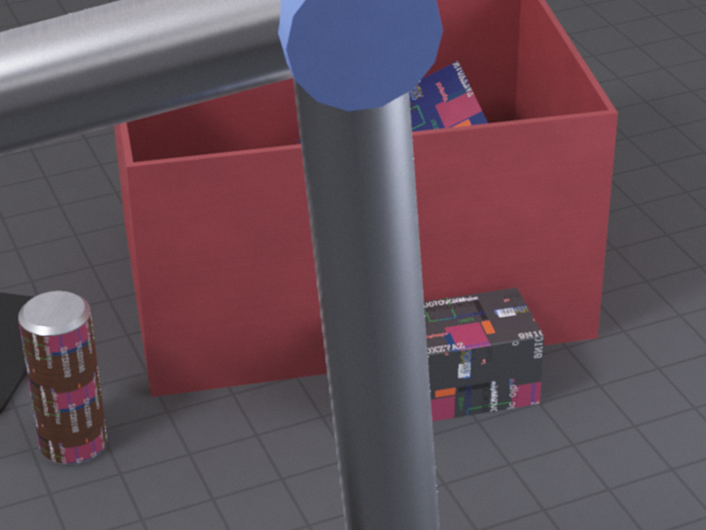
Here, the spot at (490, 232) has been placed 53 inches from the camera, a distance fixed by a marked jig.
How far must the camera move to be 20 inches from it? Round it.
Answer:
That would be 33 inches.
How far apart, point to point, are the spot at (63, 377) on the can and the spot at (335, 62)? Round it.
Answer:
It comes to 22 inches.
